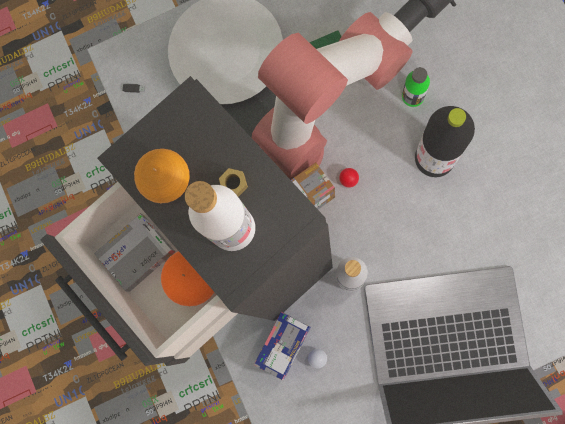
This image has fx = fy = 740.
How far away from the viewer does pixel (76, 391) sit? 223.5 centimetres
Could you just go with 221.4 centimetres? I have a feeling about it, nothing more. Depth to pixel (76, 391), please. 223.5 centimetres
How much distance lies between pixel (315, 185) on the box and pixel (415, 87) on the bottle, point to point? 29.2 centimetres
